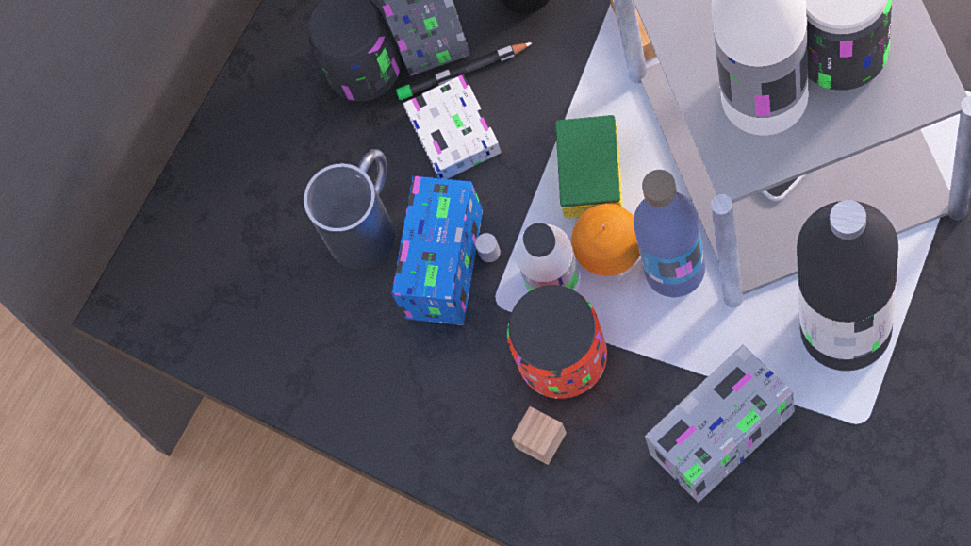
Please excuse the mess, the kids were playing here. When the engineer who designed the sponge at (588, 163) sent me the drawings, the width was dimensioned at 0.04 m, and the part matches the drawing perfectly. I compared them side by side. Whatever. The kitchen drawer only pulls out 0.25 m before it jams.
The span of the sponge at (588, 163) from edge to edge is 0.04 m.
